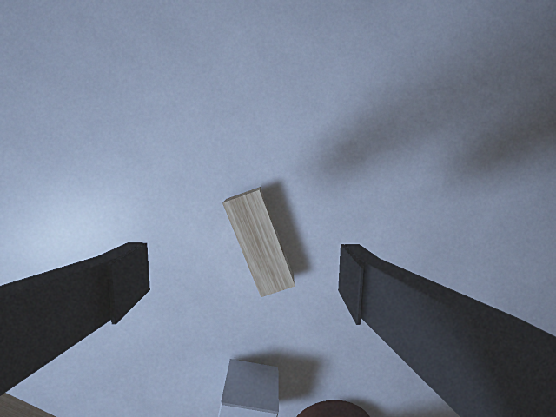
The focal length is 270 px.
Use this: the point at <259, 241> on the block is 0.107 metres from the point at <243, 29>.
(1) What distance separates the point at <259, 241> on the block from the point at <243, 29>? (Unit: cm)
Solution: Measured point to point, the point at <259, 241> on the block and the point at <243, 29> are 10.7cm apart.
